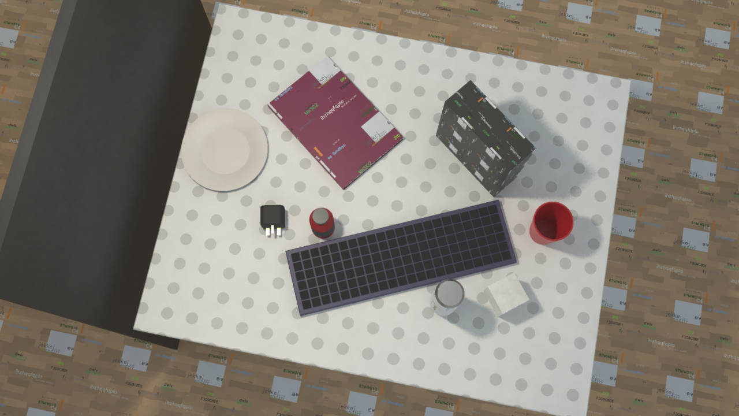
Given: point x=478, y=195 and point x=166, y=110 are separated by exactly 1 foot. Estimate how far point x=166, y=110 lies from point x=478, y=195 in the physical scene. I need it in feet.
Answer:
1 foot
